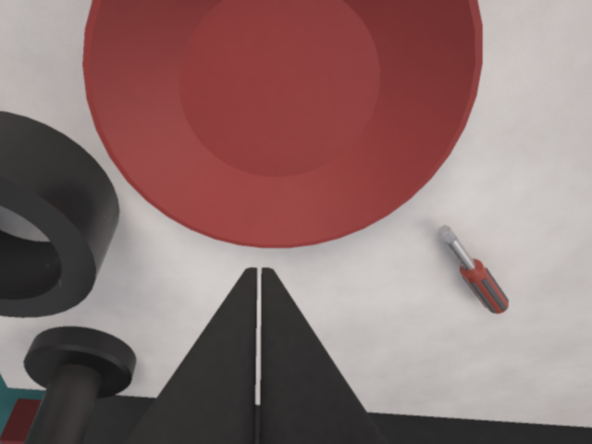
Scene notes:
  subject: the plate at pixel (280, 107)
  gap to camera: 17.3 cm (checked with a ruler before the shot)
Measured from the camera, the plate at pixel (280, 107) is 17.3 cm away.
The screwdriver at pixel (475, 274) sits 24.1 cm from the camera.
